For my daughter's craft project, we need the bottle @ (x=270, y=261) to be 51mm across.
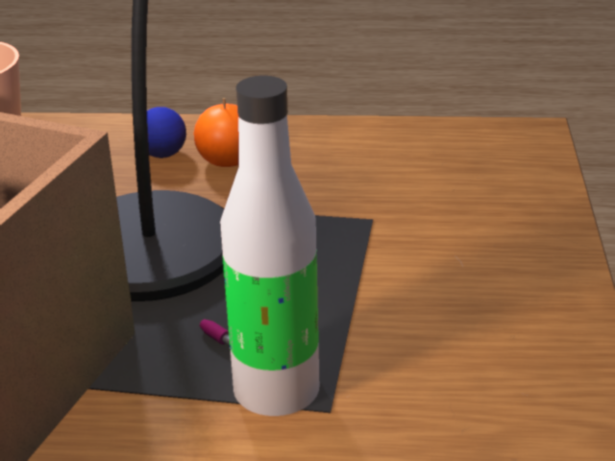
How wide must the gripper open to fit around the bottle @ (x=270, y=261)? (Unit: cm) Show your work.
Depth ≈ 69.2 cm
Edges: (223, 247), (316, 244)
Span in pixels = √((316 - 223)² + (247 - 244)²) = 93 px
Focal length ≈ 1110 px
Actual span = depth · span in pixels / focal length = 69.2 · 93 / 1110 = 5.8 cm
